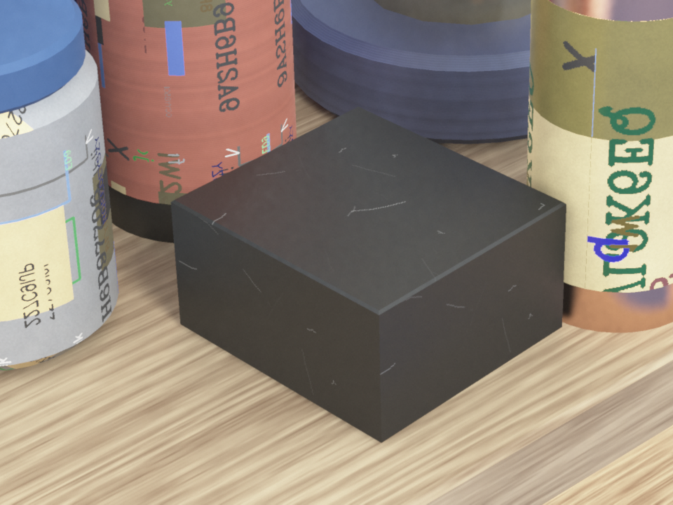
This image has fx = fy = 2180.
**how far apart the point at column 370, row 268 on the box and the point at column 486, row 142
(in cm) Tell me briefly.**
roughly 16.1 cm

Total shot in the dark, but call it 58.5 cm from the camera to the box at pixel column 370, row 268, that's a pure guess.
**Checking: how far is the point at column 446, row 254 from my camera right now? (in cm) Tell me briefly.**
Depth: 62.3 cm.

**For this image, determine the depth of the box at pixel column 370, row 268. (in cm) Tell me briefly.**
61.8 cm.

